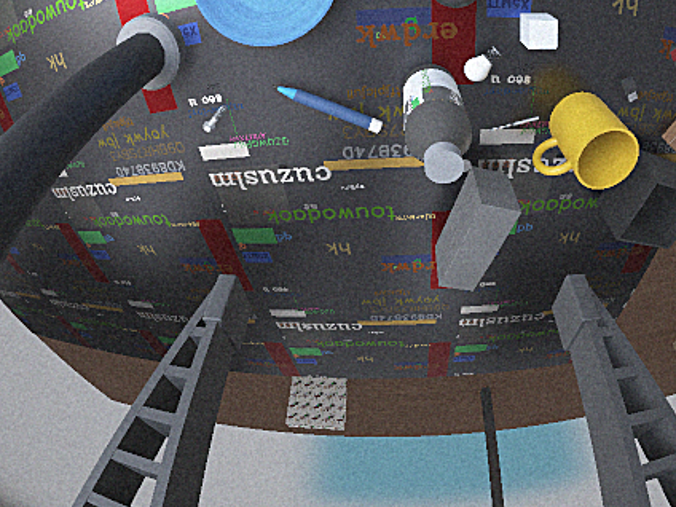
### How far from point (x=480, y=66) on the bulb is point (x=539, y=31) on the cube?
70 mm

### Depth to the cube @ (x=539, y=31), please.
283 mm

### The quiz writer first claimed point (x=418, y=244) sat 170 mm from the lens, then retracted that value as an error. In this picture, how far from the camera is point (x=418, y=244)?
550 mm

